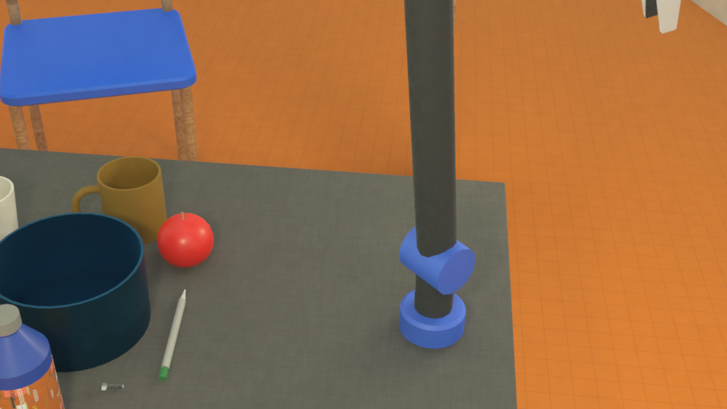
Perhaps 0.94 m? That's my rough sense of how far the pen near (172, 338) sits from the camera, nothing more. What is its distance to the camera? About 1.055 m from the camera.
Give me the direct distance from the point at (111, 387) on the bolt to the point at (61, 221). It comes to 0.221 m.
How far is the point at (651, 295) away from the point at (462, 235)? I get 1.184 m.
